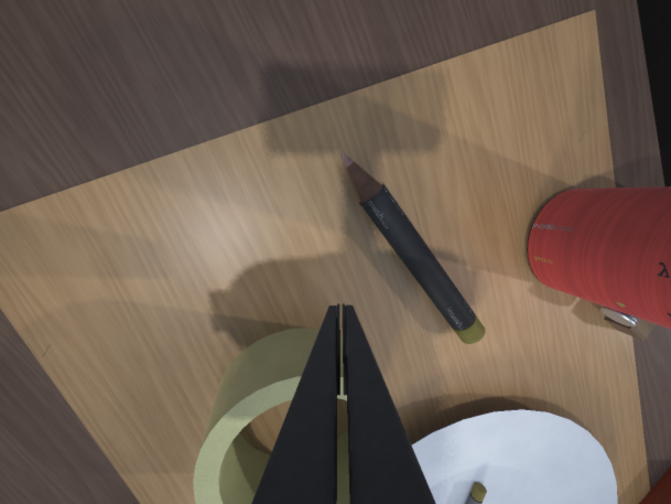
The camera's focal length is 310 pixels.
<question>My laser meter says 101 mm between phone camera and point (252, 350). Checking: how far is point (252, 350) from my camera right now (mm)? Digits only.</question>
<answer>101</answer>
